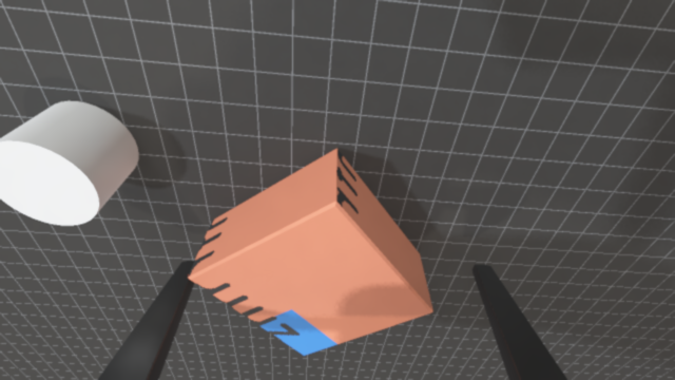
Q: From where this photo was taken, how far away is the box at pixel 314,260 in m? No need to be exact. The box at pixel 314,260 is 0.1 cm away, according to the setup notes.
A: That 0.1 cm doesn't fit this picture. I'd estimate 0.1 metres.
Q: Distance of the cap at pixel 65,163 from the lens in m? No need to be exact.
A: 0.09 metres
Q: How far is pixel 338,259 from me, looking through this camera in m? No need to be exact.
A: 0.1 metres
